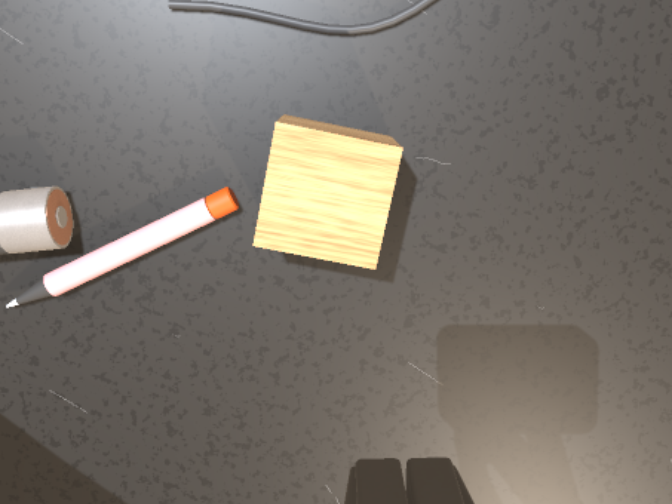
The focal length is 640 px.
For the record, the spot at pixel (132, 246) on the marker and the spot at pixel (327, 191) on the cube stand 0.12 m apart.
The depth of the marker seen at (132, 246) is 0.346 m.
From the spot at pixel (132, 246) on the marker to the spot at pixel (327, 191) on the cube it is 0.12 m.
